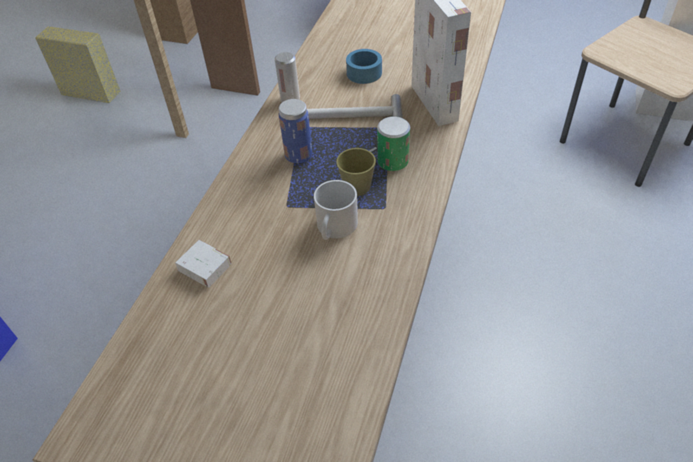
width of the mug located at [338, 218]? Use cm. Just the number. 9
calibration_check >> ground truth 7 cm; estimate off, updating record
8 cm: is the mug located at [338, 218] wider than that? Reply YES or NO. NO
